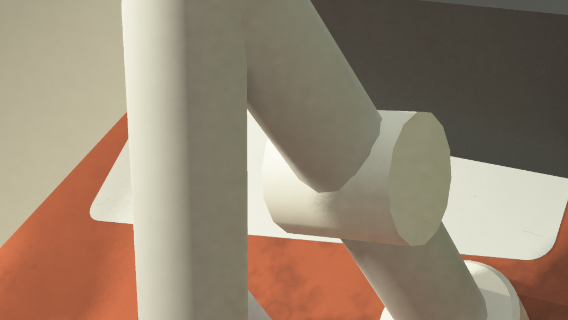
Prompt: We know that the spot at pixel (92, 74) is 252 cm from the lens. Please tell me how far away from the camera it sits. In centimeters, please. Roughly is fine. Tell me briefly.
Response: It's 252 cm away.

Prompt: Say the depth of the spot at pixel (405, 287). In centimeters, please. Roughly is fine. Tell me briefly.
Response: It's 69 cm away.

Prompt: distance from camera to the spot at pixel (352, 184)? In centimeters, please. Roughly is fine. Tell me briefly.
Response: The camera is 62 cm from the spot at pixel (352, 184).

